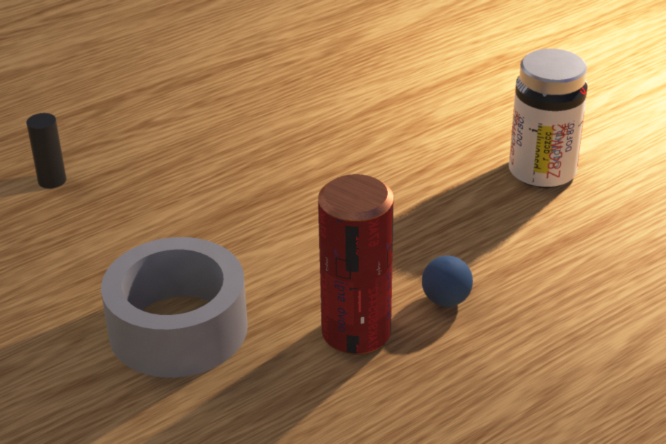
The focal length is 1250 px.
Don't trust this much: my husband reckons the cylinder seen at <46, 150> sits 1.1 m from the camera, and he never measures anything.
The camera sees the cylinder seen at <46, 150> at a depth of 1.09 m.
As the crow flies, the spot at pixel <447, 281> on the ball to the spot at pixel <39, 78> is 0.53 m.
